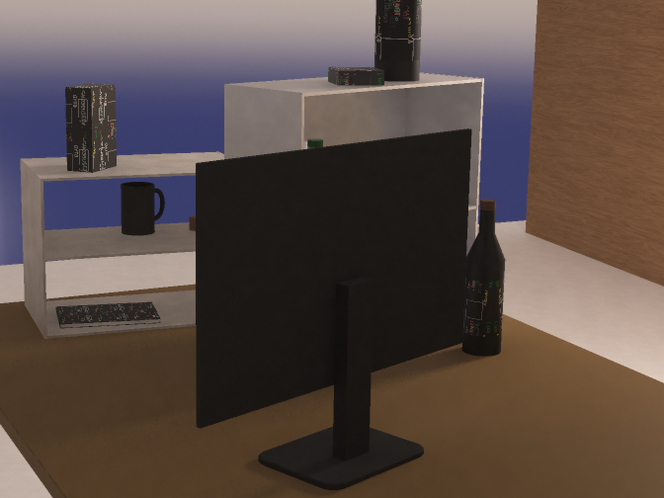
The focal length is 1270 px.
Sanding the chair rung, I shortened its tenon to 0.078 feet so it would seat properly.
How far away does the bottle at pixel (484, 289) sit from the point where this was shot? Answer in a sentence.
The z-distance from the camera to the bottle at pixel (484, 289) is 8 feet.
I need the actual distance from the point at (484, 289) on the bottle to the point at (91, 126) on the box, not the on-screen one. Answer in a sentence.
A string stretched from the point at (484, 289) on the bottle to the point at (91, 126) on the box would measure 2.7 feet.
